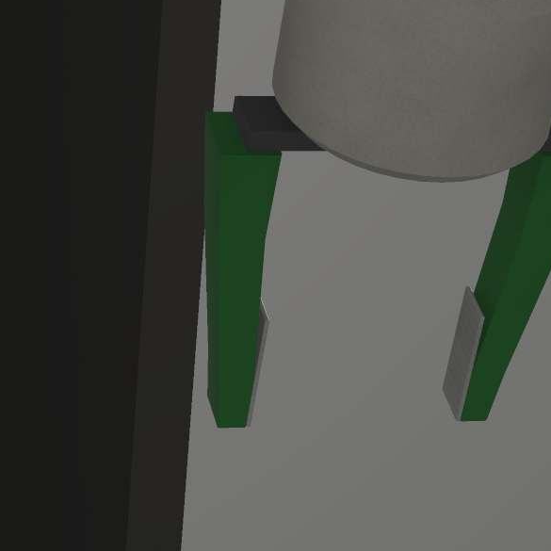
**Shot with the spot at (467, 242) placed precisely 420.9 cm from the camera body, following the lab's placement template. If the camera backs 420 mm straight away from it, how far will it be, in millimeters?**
4629 mm.

